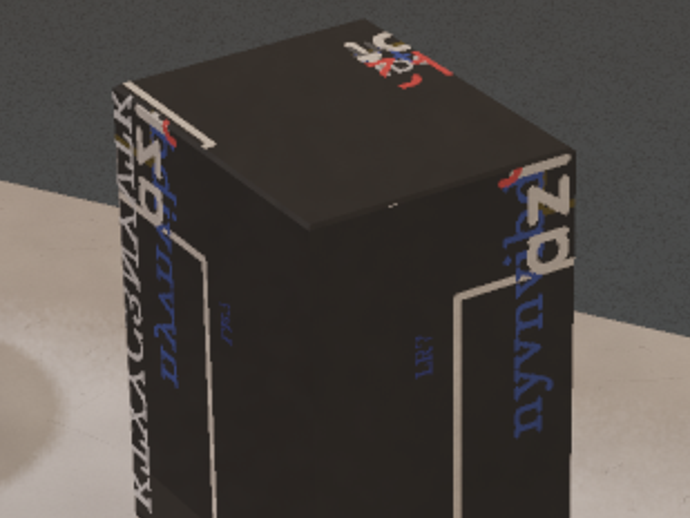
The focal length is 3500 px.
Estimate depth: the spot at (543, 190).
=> 68 cm
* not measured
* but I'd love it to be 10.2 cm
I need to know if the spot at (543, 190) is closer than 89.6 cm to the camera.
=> yes
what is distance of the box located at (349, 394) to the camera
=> 67.4 cm
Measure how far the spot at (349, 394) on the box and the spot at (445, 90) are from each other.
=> 7 cm
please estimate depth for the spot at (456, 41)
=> 322.8 cm
